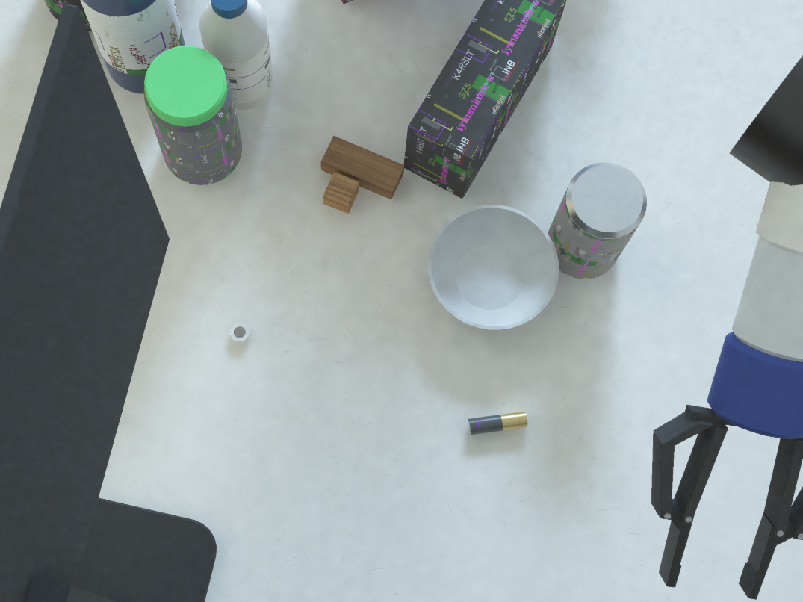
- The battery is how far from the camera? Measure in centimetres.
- about 116.8 cm
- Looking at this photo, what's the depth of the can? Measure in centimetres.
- about 110.2 cm
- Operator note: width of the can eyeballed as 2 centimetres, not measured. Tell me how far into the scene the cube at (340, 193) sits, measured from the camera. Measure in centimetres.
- about 120.9 cm
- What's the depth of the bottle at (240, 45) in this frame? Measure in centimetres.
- about 114 cm
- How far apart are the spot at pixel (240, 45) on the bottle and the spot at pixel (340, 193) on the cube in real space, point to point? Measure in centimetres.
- about 16 cm
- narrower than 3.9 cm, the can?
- no
